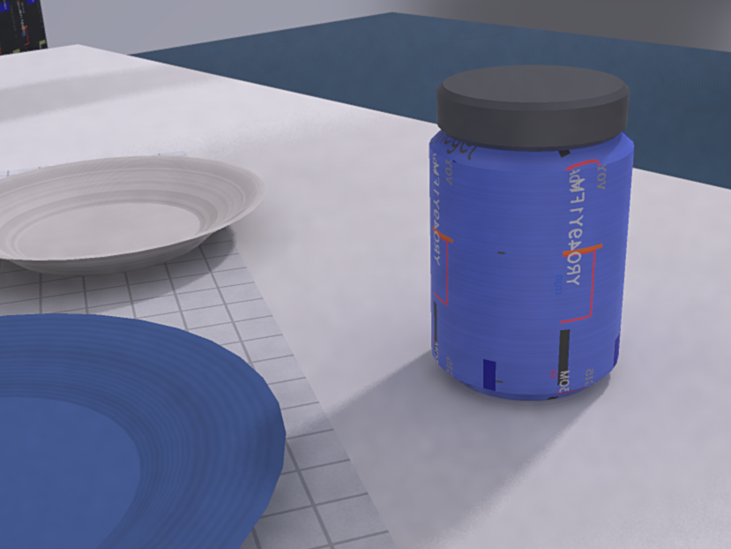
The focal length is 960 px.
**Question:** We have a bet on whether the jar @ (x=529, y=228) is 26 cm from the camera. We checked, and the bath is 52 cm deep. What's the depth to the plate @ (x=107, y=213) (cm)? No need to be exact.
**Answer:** ~51 cm.

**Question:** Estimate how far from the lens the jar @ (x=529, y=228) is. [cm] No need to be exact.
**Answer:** ~29 cm.

